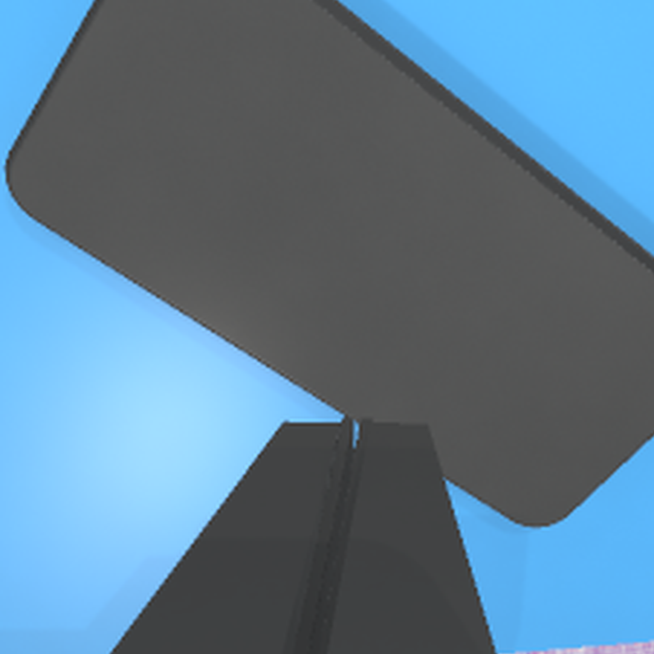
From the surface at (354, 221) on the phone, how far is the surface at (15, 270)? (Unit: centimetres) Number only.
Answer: 7.5
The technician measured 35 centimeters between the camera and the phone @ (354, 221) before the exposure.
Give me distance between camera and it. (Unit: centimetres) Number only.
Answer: 35
